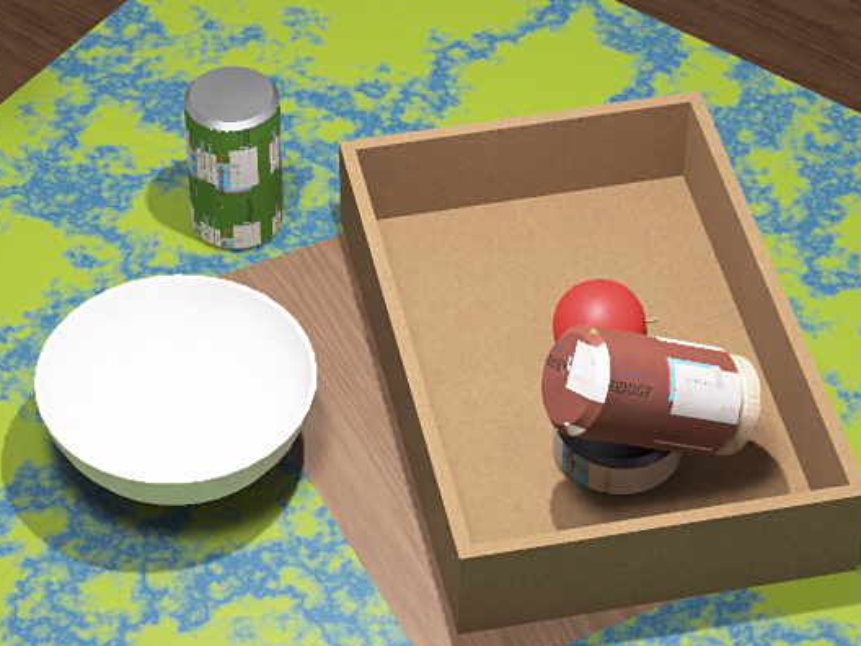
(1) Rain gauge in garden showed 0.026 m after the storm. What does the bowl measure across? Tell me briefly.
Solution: The bowl measures 0.18 m across.
